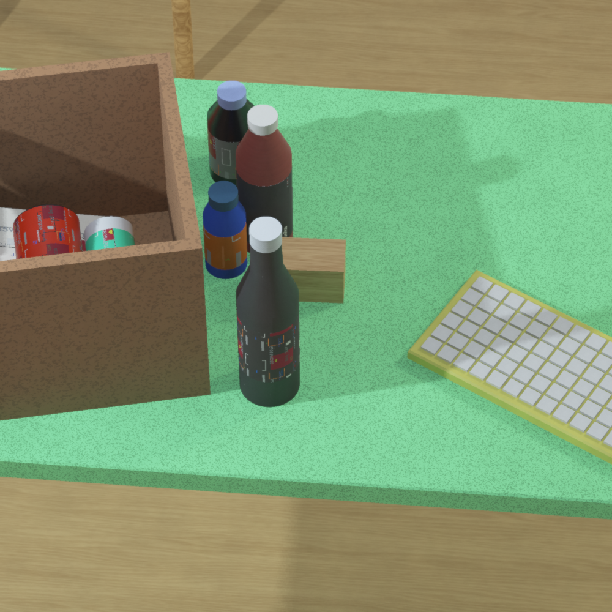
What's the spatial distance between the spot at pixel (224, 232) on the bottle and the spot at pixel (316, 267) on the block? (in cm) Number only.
10

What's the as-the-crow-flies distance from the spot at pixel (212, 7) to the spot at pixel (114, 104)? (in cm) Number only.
152

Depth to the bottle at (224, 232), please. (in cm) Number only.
249

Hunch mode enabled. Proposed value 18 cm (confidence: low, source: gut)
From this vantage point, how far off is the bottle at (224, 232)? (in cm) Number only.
249

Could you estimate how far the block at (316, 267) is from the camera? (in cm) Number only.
249

